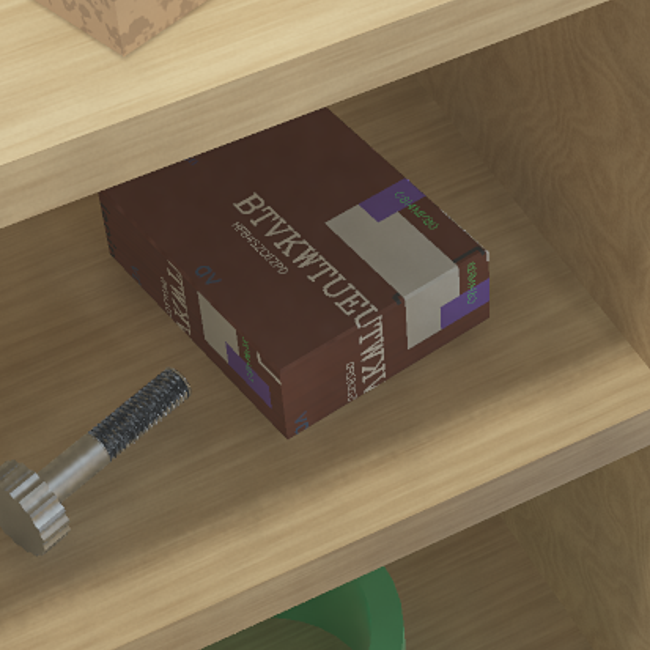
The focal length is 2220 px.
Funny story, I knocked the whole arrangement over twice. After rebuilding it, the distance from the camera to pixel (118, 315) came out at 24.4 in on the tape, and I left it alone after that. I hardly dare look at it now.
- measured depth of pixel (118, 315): 24.4 in.
